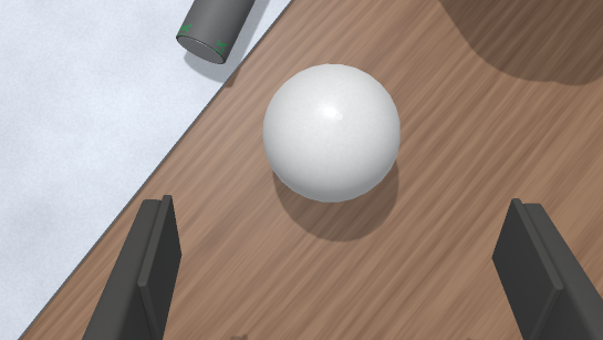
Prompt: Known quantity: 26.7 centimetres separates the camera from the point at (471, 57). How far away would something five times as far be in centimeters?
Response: 133.5 centimetres

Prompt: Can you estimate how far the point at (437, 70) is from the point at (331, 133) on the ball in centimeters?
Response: Approx. 9.4 centimetres

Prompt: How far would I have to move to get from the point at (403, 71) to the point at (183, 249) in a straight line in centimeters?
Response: Approx. 13.6 centimetres

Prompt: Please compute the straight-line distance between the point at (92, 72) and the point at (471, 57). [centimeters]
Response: Approx. 18.5 centimetres

